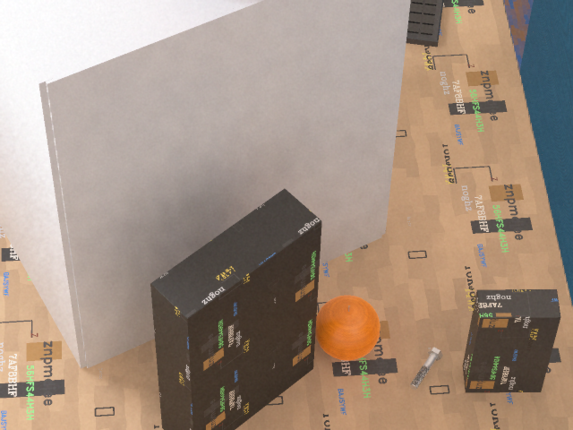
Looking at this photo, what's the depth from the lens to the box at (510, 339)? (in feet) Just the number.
6.3
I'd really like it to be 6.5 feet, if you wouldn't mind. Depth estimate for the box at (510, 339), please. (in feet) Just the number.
6.3
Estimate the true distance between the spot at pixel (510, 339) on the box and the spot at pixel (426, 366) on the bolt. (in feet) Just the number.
0.5
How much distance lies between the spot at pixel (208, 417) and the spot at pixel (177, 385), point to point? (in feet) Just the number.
0.2
